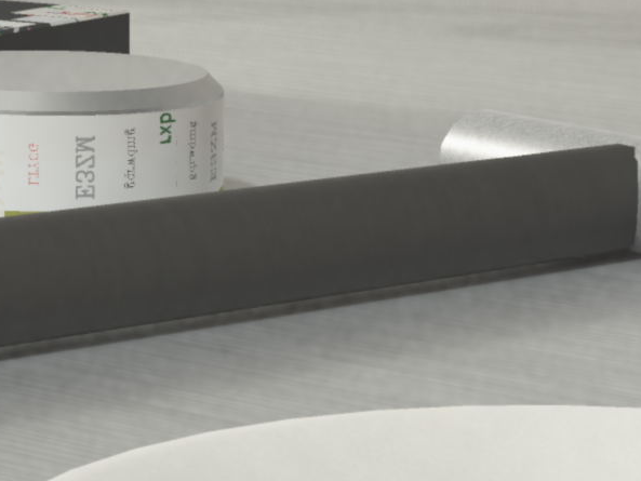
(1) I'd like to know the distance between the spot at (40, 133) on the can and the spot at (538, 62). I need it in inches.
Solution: 15.4 inches
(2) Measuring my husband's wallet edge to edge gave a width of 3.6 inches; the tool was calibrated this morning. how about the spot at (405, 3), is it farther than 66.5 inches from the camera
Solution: No
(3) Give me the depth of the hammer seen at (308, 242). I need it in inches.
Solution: 23.6 inches
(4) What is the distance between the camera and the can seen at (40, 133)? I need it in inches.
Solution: 26.4 inches
